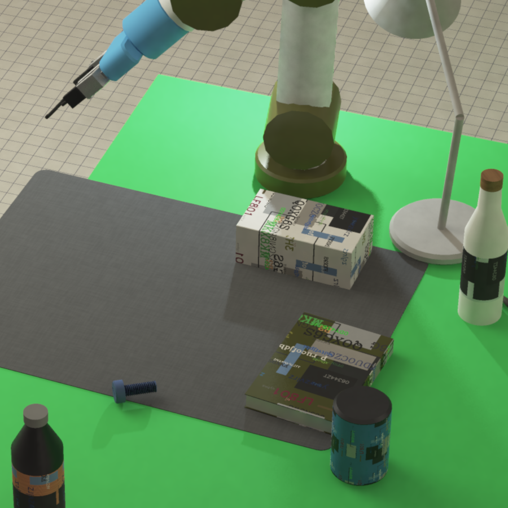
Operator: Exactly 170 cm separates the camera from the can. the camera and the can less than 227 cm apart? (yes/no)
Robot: yes
